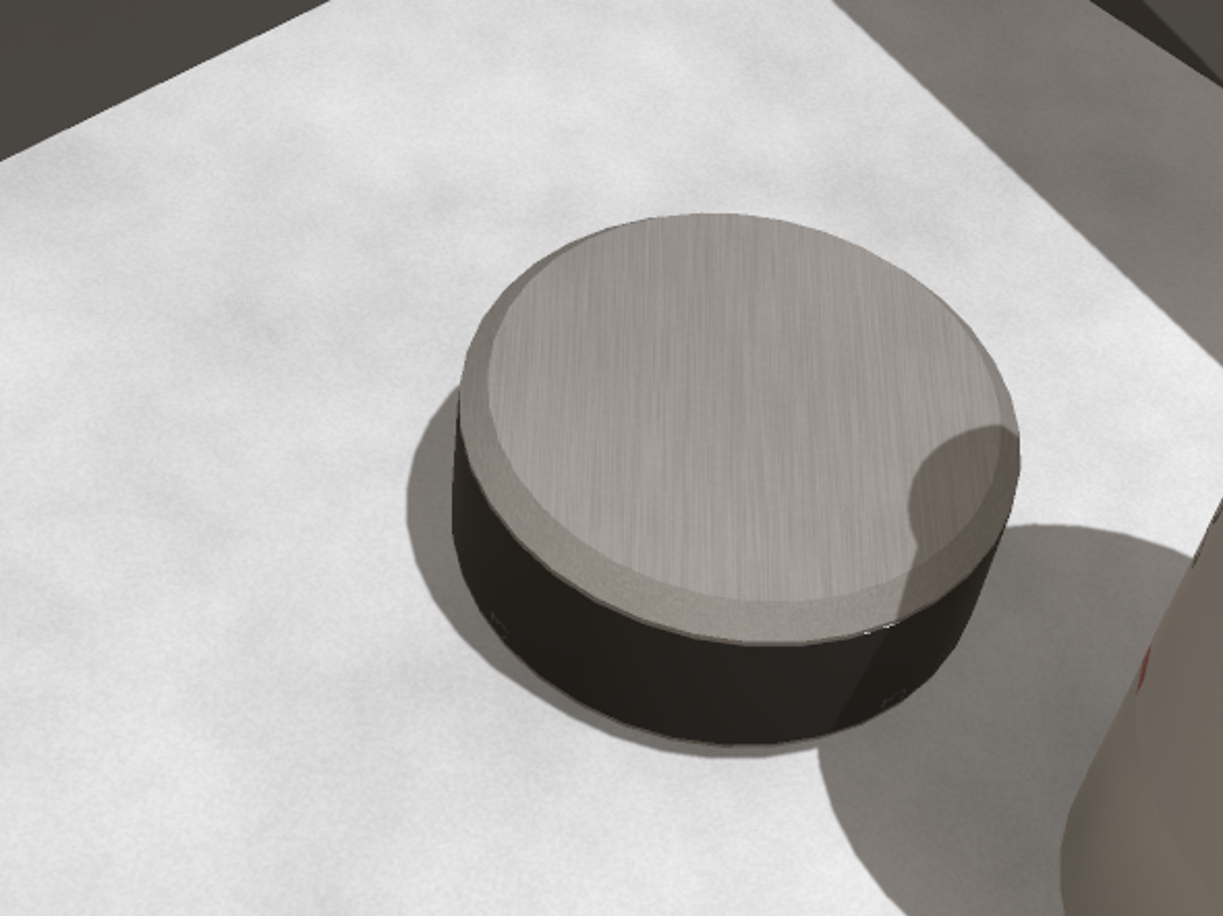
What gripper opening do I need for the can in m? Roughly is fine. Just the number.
0.08
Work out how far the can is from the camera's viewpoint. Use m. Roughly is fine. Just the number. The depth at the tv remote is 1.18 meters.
0.32
